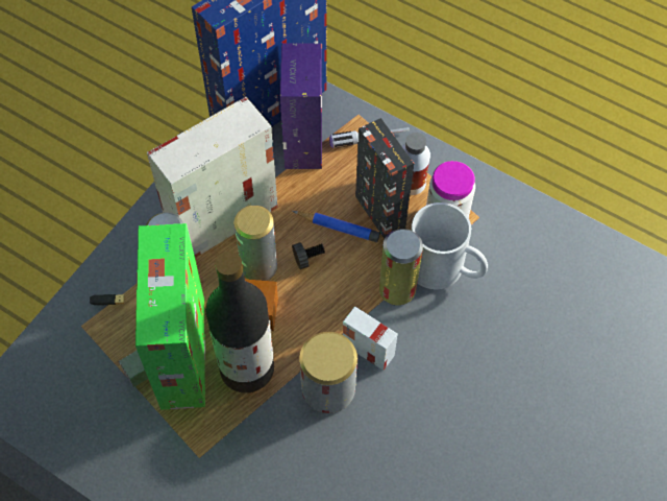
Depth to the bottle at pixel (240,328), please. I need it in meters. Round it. 1.2 m
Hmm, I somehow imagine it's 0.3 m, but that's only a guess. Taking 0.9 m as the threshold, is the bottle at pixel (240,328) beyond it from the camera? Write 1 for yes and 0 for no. 1
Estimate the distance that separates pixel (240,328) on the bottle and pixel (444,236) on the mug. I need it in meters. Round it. 0.4 m
